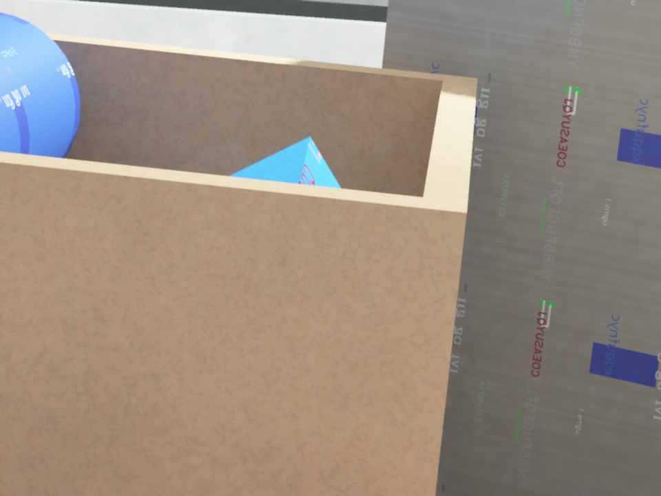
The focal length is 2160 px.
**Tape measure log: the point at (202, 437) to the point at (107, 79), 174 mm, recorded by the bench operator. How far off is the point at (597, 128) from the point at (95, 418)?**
209 mm

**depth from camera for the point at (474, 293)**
661 mm

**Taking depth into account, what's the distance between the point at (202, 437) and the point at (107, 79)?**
174 mm

